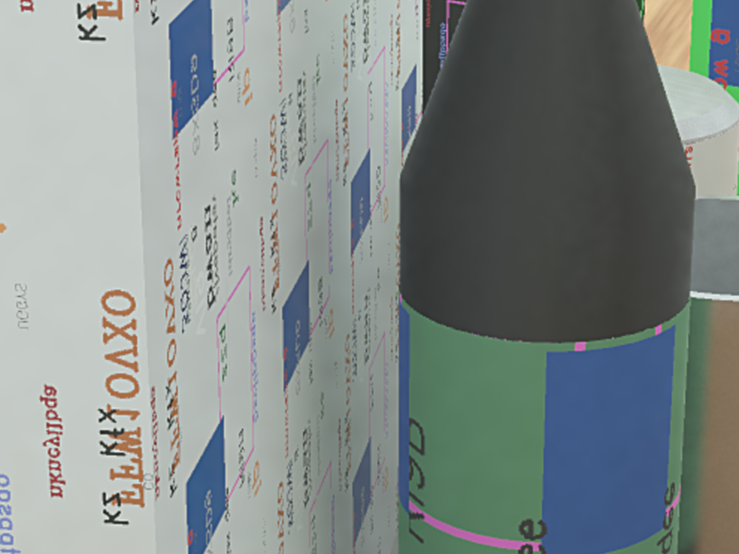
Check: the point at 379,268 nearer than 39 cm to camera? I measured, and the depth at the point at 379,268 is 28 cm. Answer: yes
